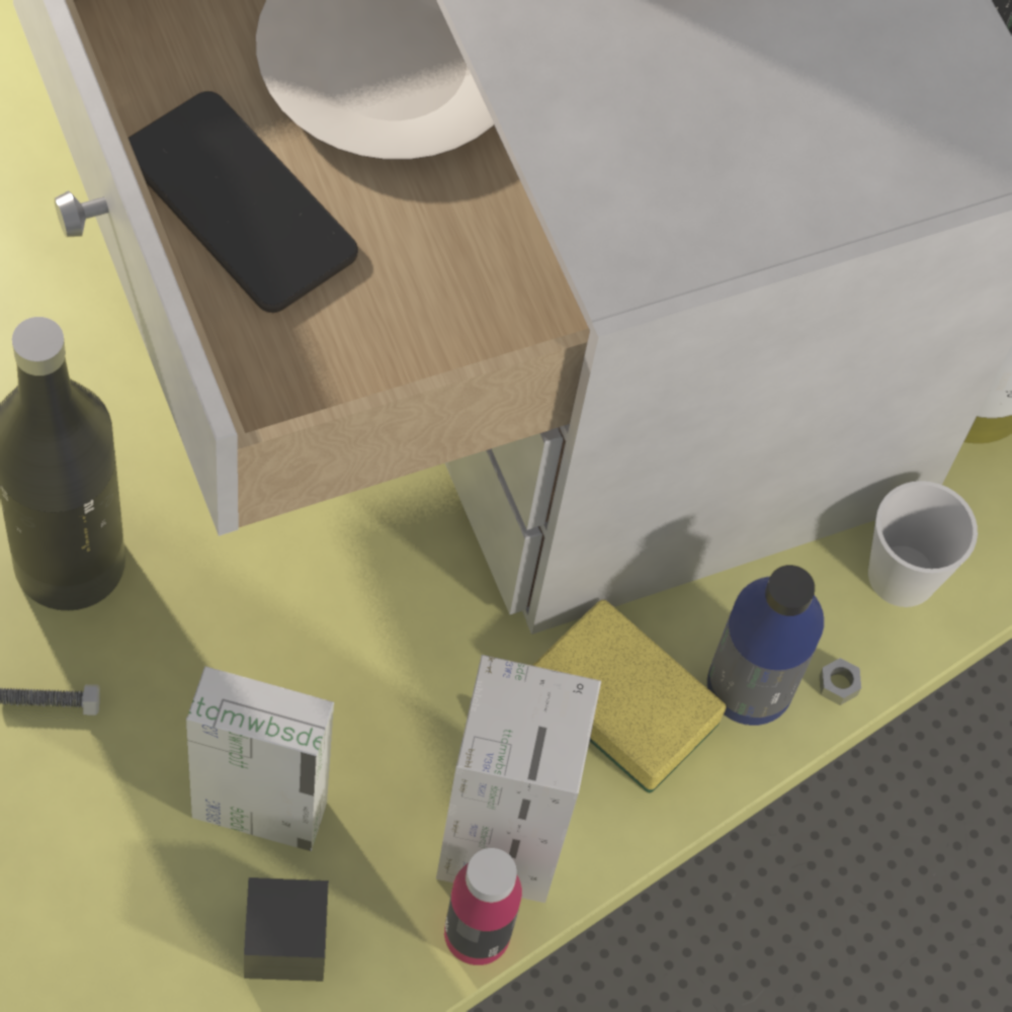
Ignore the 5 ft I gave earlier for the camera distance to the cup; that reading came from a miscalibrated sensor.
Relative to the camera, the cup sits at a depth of 6.2 ft.
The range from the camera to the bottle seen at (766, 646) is 5.7 ft.
